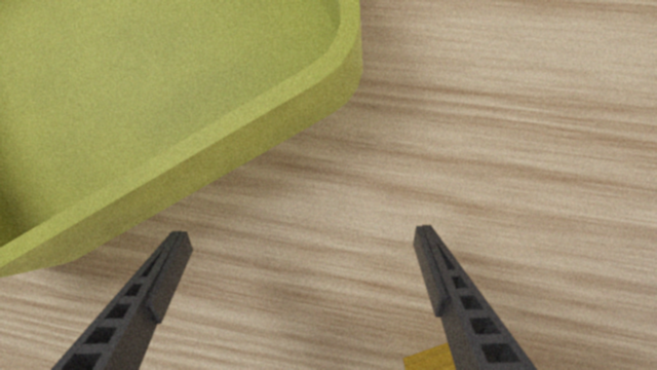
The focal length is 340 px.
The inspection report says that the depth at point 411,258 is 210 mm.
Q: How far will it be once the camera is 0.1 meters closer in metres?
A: 0.11 meters
